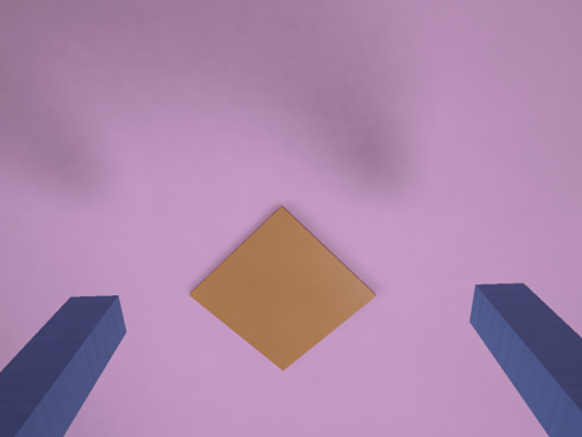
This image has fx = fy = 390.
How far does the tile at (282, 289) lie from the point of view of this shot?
17.4 cm
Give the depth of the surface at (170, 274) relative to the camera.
17.4 cm
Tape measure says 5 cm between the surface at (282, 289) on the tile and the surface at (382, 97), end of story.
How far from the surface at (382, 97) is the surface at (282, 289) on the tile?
5 cm
